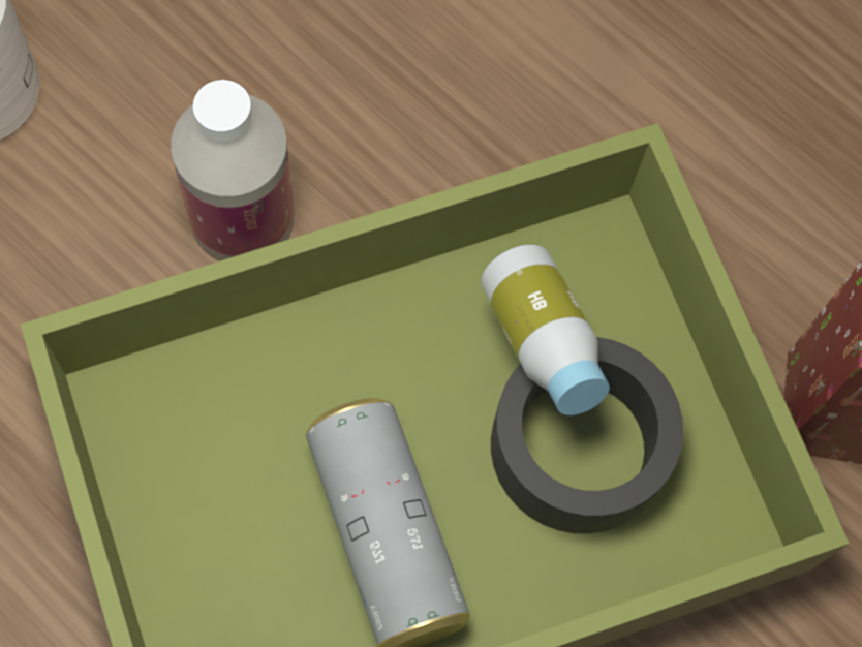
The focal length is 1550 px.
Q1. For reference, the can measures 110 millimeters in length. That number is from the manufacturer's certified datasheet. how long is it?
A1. 110 millimeters

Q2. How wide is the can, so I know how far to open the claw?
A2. 42 millimeters

